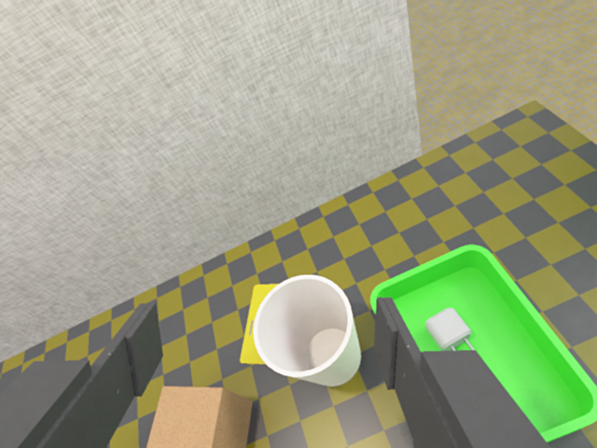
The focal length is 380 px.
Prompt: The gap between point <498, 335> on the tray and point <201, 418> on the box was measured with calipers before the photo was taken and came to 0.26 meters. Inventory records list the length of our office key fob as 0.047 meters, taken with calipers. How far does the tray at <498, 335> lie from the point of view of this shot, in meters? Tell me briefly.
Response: 0.323 meters.

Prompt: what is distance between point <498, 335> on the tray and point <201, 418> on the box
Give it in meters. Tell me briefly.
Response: It's 0.26 meters.

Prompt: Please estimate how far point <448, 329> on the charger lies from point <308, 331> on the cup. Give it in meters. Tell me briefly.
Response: 0.127 meters

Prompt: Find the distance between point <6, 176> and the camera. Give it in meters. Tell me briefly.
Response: It's 0.678 meters away.

